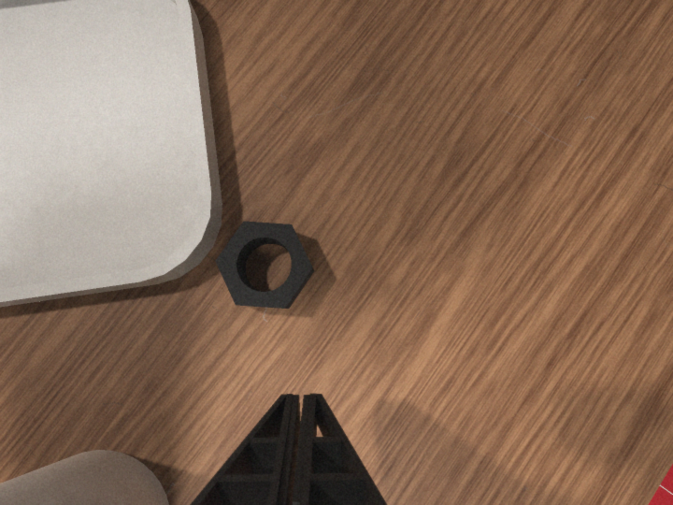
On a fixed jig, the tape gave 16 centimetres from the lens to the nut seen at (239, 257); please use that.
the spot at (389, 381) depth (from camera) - 17 centimetres
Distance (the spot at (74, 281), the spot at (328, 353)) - 10 centimetres
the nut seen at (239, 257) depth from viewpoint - 16 centimetres
